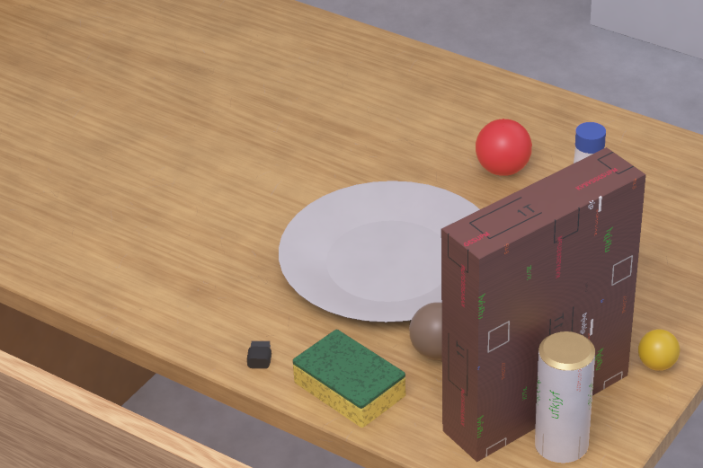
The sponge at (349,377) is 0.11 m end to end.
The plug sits 1.88 m from the camera.
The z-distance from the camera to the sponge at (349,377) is 1.83 m.
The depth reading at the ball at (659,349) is 1.85 m.
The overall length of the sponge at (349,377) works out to 0.11 m.
